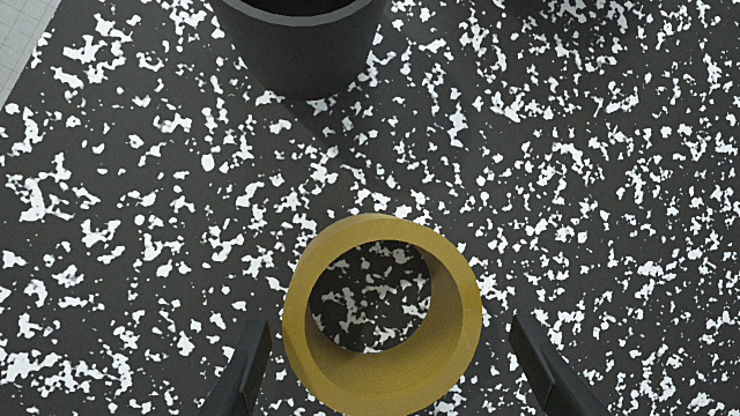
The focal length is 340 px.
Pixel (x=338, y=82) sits 18.1 cm from the camera.
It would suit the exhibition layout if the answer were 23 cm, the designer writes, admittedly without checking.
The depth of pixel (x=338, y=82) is 18.1 cm.
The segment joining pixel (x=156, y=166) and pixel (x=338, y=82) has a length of 11 cm.
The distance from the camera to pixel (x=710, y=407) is 24.7 cm.
